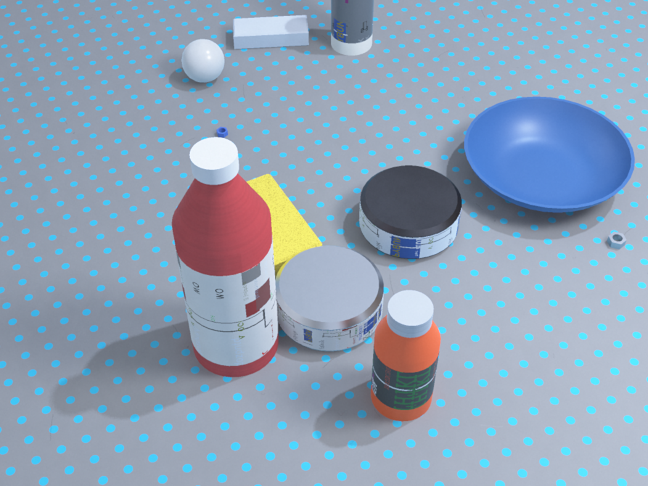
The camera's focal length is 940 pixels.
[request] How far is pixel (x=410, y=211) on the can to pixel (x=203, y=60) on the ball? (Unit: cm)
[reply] about 28.2 cm
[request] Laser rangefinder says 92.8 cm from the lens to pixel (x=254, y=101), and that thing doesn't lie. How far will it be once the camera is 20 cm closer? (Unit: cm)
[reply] 72.8 cm
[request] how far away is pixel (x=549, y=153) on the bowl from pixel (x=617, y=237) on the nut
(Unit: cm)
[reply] about 11.2 cm
